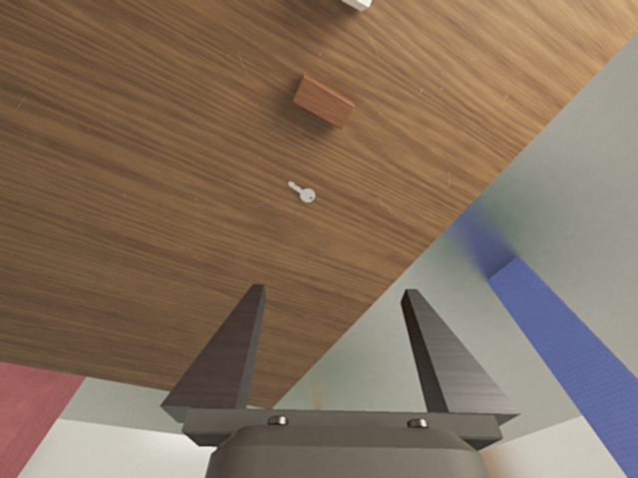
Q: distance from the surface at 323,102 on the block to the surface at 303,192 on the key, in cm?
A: 12.7 cm
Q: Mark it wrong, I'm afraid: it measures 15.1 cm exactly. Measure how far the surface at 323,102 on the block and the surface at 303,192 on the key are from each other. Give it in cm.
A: 15.1 cm
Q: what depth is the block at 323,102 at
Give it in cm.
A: 34.1 cm
